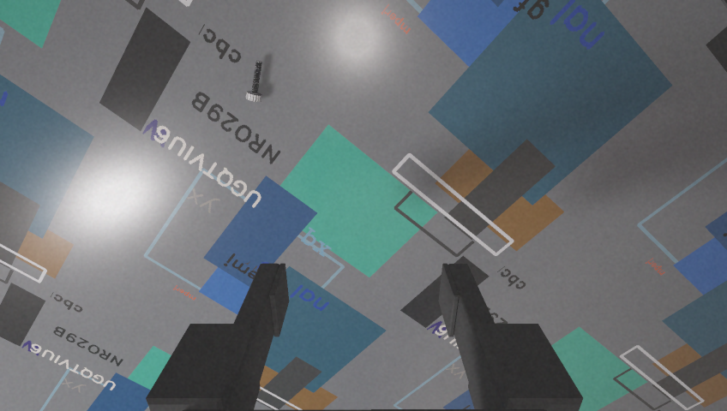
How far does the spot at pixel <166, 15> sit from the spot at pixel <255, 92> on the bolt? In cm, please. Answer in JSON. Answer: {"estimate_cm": 4.9}
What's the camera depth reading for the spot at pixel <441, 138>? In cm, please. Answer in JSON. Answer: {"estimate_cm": 18.4}
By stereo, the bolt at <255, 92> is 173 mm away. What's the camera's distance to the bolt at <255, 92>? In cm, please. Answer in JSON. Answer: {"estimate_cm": 17.3}
